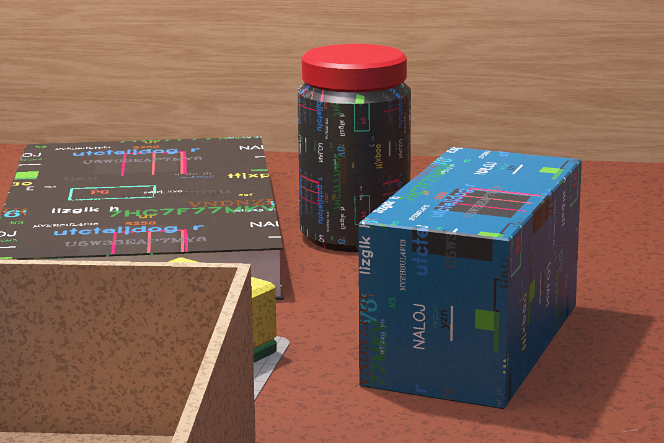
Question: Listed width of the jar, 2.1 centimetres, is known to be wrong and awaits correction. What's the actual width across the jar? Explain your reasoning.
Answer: Distance from the camera ~ 83.2 cm
Endpoints: (298, 147), (410, 147)
Apparent size = 410 - 298 = 112 px
Focal length ~ 1550 px
Actual size = distance from the camera * apparent size / focal length = 83.2 * 112 / 1550 = 6.0 cm
